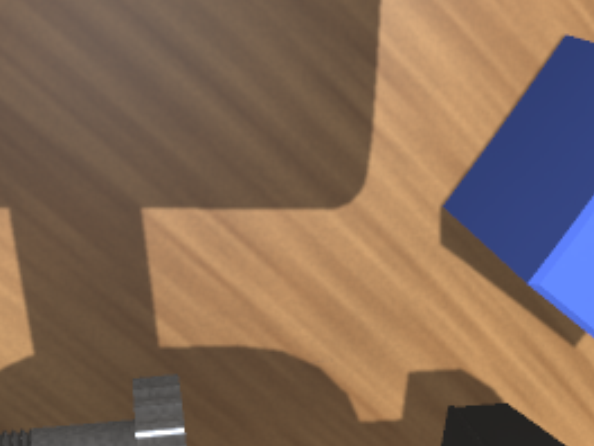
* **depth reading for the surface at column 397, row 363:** 134 millimetres
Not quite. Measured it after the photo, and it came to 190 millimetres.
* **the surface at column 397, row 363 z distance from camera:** 190 millimetres
